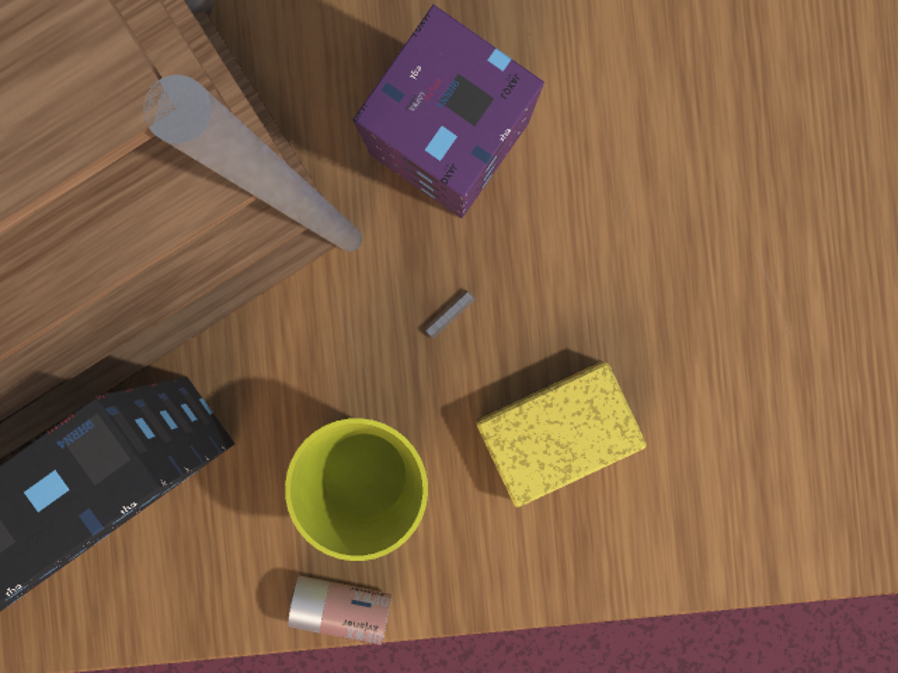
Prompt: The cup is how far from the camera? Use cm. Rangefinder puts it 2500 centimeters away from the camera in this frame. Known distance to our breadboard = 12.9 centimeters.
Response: About 103.2 centimeters, going by the photo. Is 2500 centimeters a typo?

